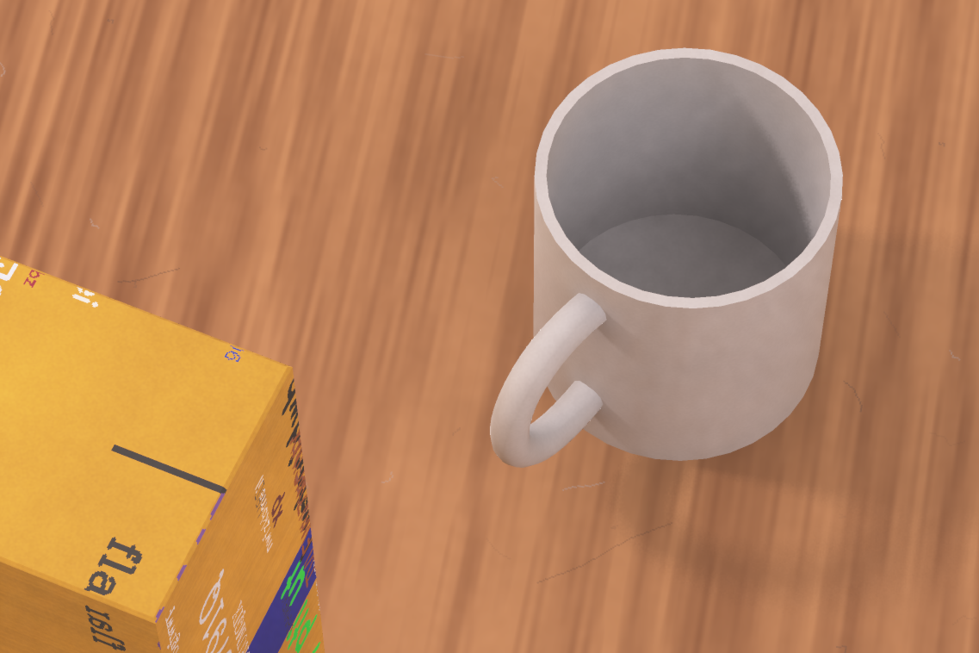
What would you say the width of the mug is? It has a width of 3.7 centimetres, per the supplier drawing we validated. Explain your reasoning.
Real span = 3.7 cm (from the question)
No estimate is needed, so the answer is 3.7 cm.
